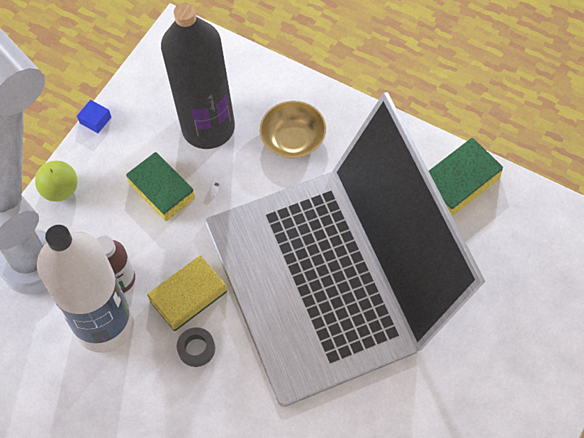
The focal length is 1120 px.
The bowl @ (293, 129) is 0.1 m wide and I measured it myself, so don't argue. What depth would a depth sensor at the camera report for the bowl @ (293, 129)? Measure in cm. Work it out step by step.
Actual size = 10.0 cm (as stated)
Opposite edges: (259, 129), (325, 129)
Size in pixels = 325 − 259 = 66 px
Distance from the camera = focal length × actual size ÷ size in pixels = 1120 × 10.0 ÷ 66 = 169.7 cm
